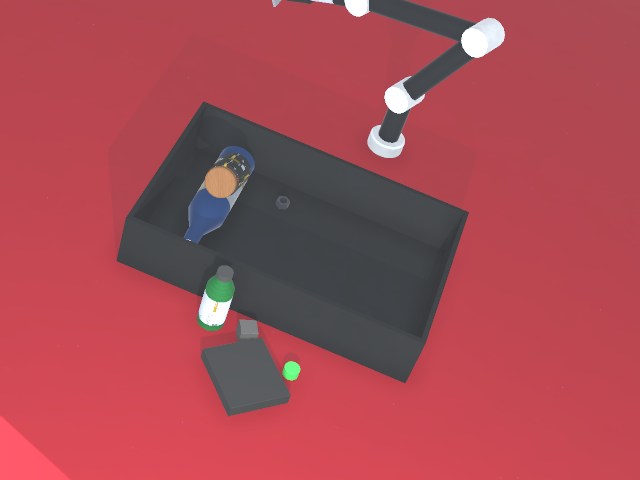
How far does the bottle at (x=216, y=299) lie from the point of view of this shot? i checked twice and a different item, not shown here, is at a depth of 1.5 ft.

7.2 ft

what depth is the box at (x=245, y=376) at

7.2 ft

